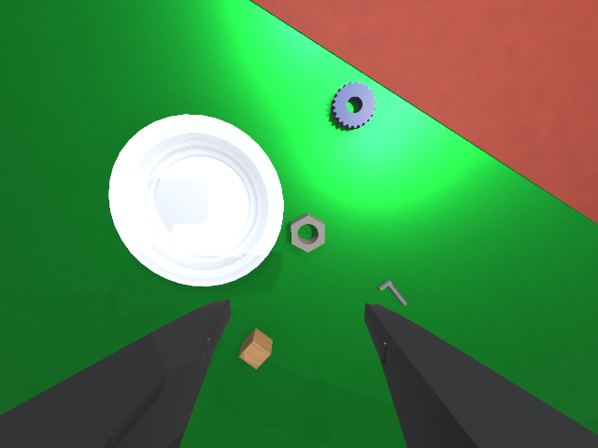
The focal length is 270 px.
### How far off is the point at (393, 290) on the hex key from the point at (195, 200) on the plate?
Somewhere around 224 mm.

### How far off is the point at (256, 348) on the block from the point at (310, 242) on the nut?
roughly 124 mm

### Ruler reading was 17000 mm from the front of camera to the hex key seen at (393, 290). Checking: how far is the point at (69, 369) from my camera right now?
The camera is 309 mm from the point at (69, 369).

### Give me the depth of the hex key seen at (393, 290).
That 17000 mm doesn't fit this picture. I'd estimate 290 mm.

